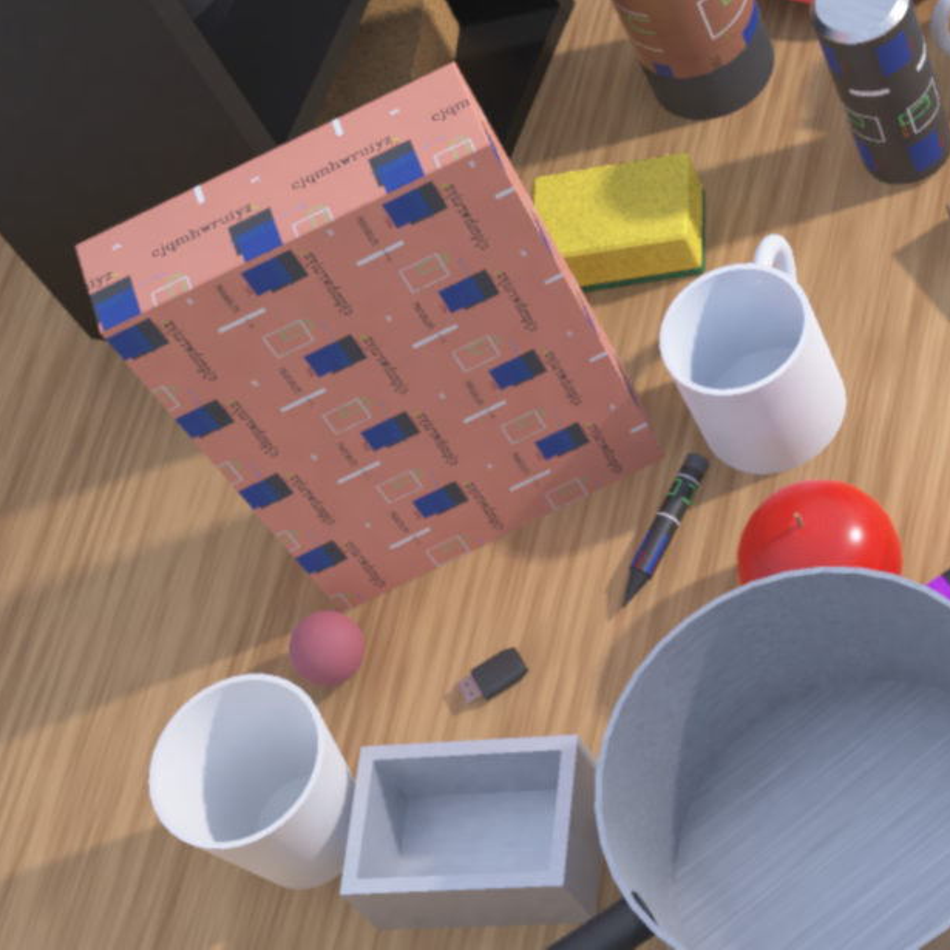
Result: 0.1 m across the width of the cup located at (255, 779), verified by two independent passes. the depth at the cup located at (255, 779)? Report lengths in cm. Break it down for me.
True size ~ 10.0 cm (given)
Edge pixels: (166, 728), (349, 813)
Size in the image = sqrt((349 - 166)**2 + (813 - 728)**2) = 202 px
Focal length ~ 2520 px
Depth = focal length * true size / size in the image = 2520 * 10.0 / 202 = 124.8 cm
